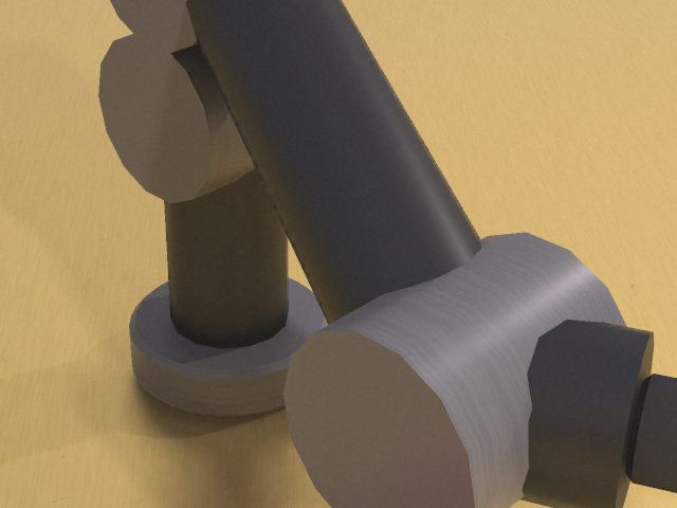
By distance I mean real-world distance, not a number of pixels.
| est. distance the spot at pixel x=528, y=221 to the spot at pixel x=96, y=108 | 42.3 cm |
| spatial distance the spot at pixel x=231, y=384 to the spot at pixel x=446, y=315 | 31.2 cm |
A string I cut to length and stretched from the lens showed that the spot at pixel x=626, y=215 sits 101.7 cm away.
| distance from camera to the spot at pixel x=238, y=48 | 60.4 cm |
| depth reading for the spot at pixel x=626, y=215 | 101.7 cm |
